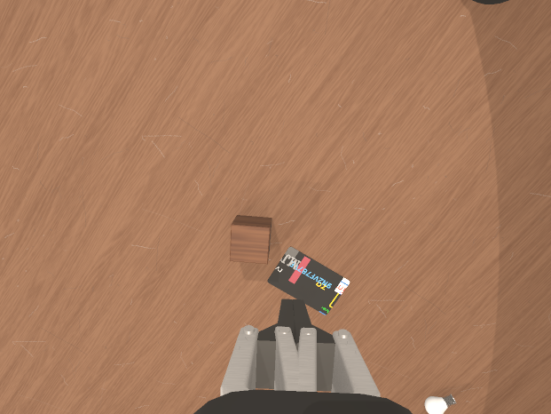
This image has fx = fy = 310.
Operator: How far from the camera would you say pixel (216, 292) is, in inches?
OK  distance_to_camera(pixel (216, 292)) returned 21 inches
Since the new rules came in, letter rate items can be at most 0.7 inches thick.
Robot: 21
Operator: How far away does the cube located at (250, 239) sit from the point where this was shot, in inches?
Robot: 17.8
